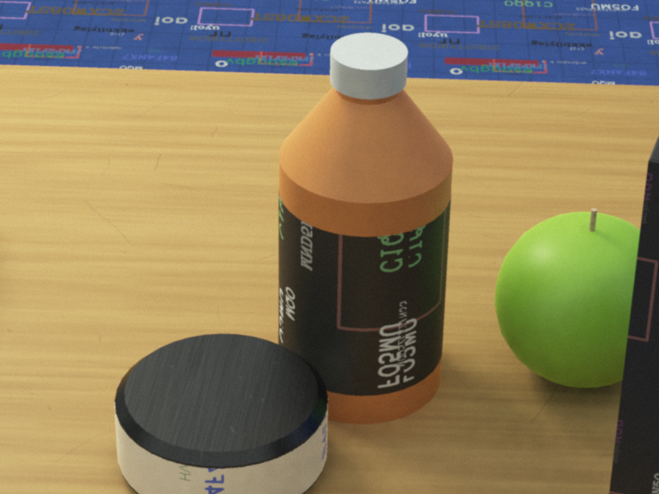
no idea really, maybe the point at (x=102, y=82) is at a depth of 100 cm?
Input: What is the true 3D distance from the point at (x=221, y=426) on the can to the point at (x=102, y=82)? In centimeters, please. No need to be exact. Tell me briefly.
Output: roughly 34 cm
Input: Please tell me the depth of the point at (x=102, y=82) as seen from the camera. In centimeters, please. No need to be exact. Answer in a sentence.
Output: I'd say 111 cm.
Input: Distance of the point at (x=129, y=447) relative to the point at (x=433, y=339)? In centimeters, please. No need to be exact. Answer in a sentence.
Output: It's about 14 cm.
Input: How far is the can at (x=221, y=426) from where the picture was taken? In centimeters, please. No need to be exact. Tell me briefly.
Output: Around 82 cm.
